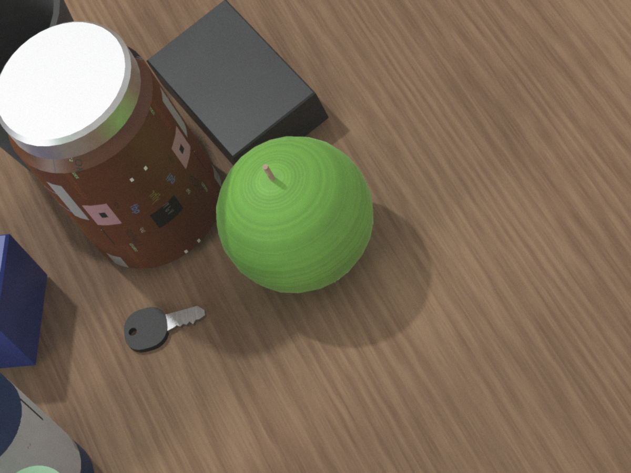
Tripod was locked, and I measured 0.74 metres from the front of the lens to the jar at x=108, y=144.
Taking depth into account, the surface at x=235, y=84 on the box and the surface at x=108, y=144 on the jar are 0.11 metres apart.
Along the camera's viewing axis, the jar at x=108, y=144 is 0.74 metres out.
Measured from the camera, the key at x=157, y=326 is 0.81 metres away.
